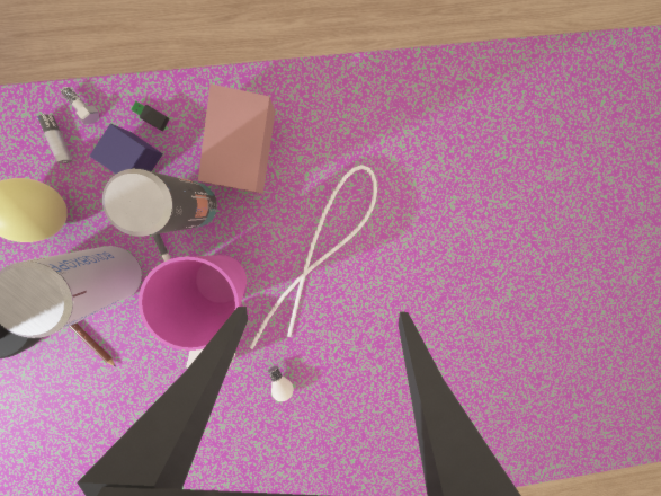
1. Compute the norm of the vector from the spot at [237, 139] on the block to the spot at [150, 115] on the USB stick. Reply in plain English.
Around 11.5 cm, point to point.
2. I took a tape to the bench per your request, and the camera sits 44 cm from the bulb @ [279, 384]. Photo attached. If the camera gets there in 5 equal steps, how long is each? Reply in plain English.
It works out to 8.8 cm.
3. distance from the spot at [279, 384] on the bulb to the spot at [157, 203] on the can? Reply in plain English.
It comes to 28.3 cm.
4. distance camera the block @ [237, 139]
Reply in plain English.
The depth is 36.9 cm.
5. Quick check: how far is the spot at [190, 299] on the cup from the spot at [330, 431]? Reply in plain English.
I get 27.8 cm.
